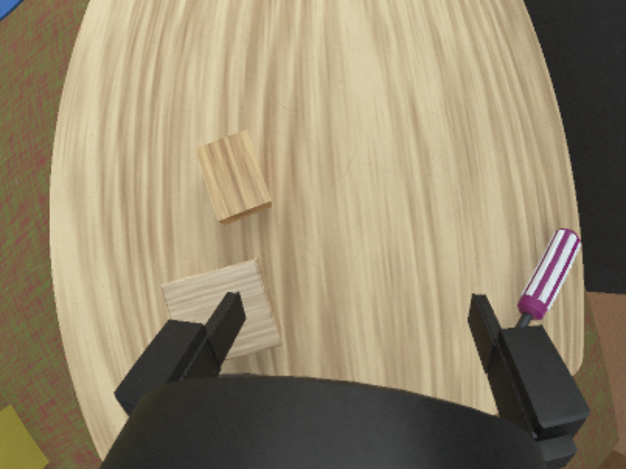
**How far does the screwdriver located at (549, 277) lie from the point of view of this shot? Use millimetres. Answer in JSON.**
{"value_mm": 178}

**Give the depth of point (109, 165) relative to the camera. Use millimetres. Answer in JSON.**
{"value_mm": 171}

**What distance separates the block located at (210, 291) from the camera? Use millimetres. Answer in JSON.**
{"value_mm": 138}

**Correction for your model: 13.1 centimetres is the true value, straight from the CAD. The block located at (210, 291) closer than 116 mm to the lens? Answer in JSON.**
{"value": false}

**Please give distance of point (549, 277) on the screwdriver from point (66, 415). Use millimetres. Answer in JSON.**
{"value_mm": 329}

